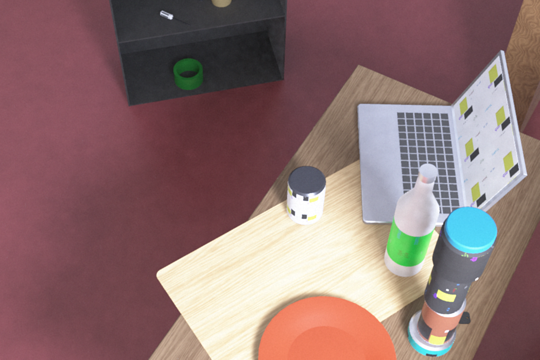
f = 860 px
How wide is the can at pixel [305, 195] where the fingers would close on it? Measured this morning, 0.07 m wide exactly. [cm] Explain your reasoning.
Real size ≈ 7.0 cm (your figure)
Answer: 7.0 cm
